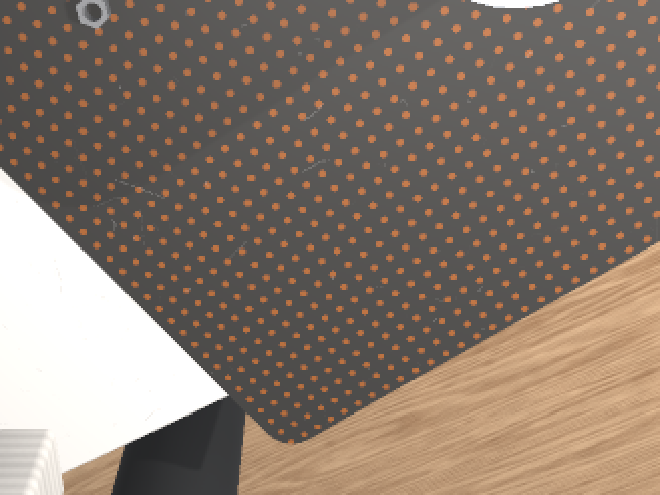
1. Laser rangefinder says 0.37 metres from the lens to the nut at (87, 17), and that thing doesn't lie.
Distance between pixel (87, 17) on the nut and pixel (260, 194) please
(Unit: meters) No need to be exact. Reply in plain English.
Taking depth into account, pixel (87, 17) on the nut and pixel (260, 194) are 0.12 metres apart.
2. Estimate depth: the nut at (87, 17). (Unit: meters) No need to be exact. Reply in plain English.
Measured from the camera, the nut at (87, 17) is 0.37 metres away.
